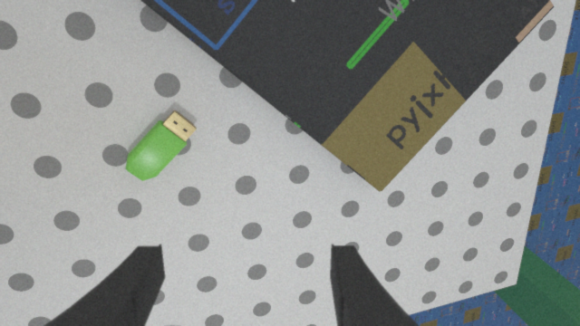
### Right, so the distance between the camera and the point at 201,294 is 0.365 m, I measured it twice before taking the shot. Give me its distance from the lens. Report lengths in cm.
36.5 centimeters.

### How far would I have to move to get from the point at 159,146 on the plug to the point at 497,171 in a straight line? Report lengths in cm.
About 28.9 centimeters.

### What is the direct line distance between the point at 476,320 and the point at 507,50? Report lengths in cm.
About 241.3 centimeters.

